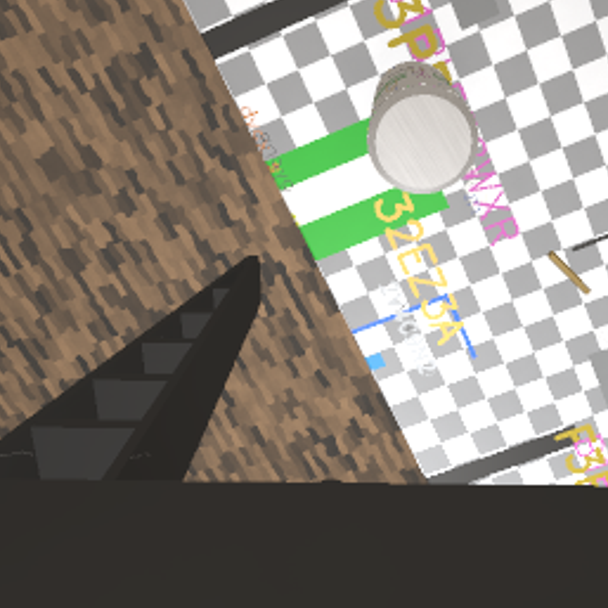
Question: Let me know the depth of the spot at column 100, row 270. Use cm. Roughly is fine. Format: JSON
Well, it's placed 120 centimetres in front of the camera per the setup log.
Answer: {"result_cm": 120}

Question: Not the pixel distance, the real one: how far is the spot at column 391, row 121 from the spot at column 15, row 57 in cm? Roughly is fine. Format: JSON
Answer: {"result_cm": 100}

